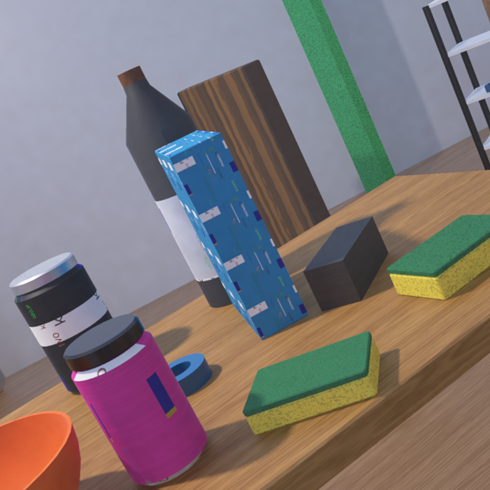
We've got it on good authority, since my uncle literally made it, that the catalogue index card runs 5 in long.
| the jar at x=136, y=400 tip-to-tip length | 5 in. |
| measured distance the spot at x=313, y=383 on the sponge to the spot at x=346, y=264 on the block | 8 in. |
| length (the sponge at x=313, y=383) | 5 in. |
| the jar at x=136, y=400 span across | 3 in. |
